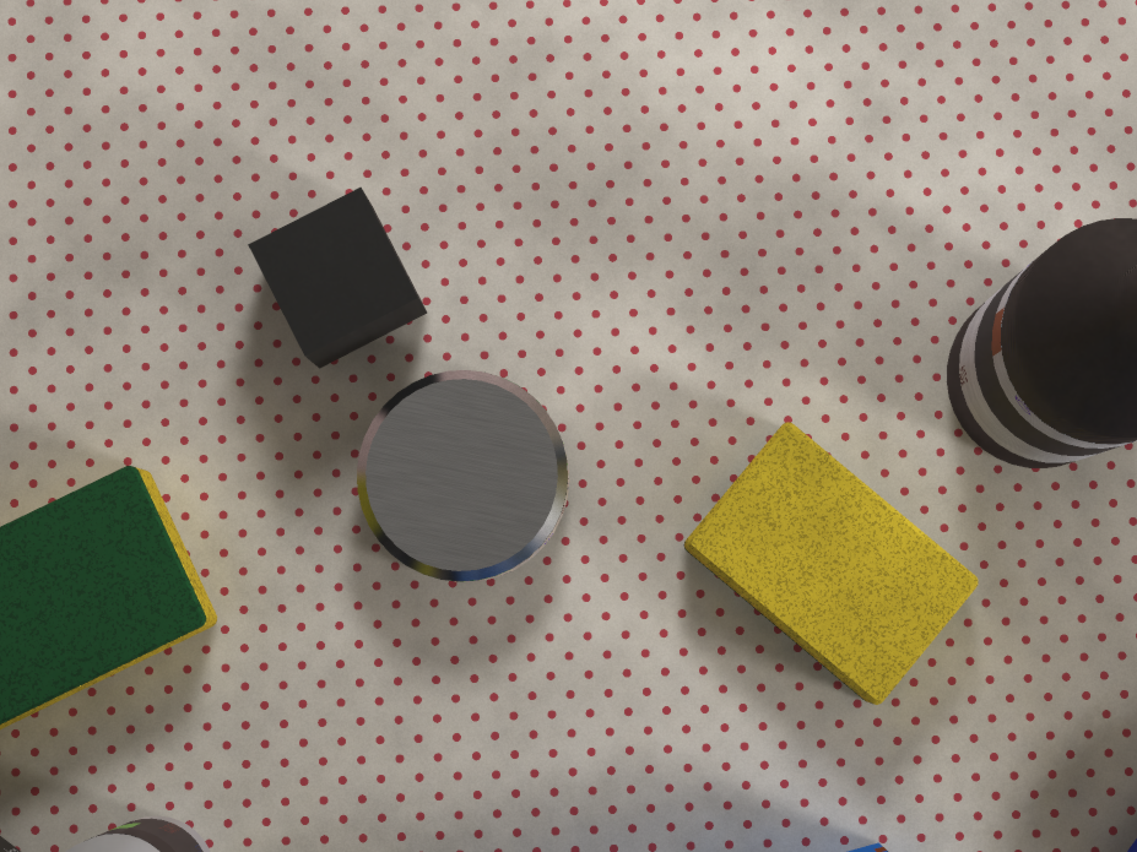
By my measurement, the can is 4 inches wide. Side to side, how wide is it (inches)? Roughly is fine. 4
